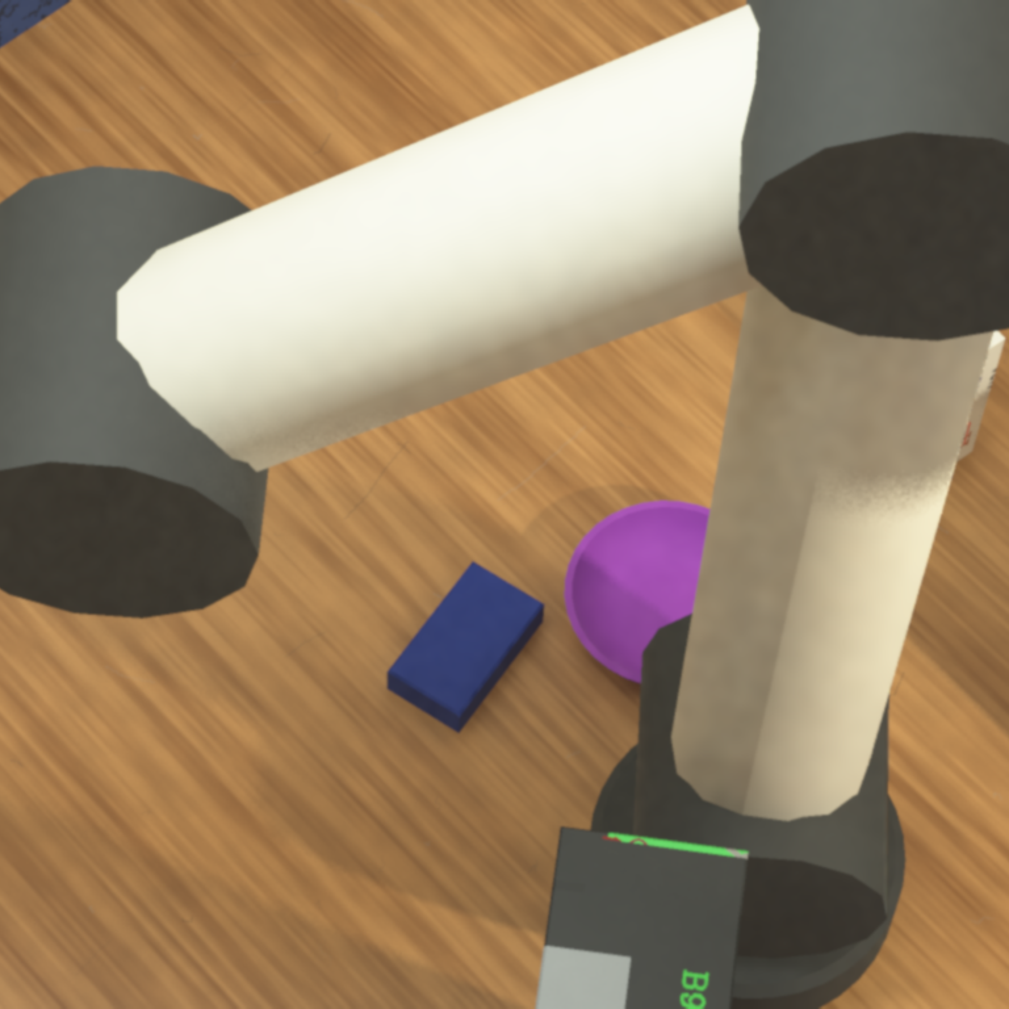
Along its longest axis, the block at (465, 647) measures 0.06 meters.
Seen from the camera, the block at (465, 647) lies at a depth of 1.34 meters.
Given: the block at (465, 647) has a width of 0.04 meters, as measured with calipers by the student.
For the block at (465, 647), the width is 0.04 meters.
